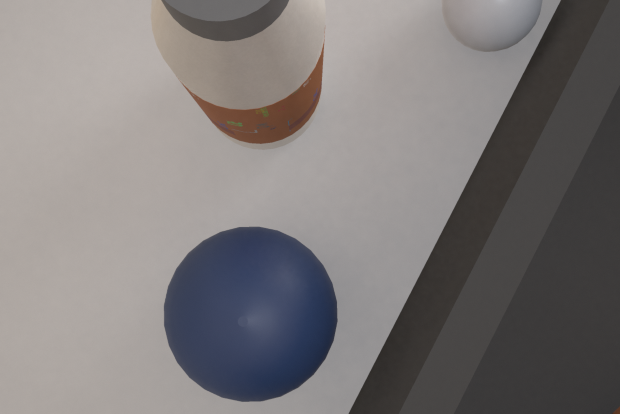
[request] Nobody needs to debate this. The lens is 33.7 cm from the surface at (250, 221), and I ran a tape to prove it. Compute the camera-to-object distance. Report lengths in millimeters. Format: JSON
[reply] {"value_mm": 337}
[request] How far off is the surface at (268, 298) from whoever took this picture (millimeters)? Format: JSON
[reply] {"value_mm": 263}
